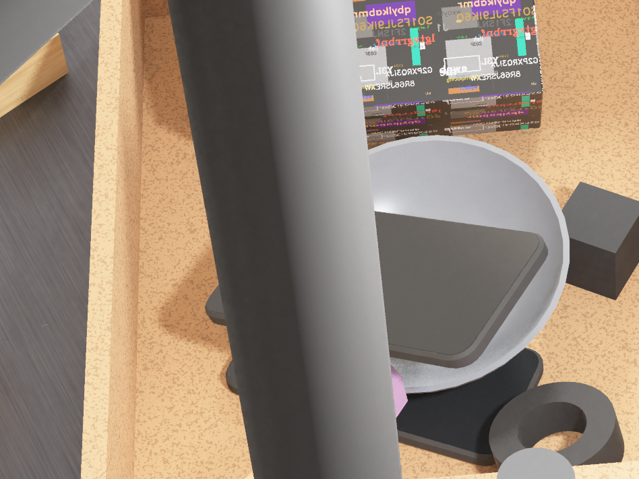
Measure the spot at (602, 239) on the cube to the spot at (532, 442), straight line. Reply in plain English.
Close to 11 centimetres.
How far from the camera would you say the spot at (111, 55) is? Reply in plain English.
121.5 centimetres from the camera.
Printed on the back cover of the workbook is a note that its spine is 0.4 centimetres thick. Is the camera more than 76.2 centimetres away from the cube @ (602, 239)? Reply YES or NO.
YES
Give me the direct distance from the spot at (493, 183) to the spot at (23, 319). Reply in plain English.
Somewhere around 24.3 centimetres.
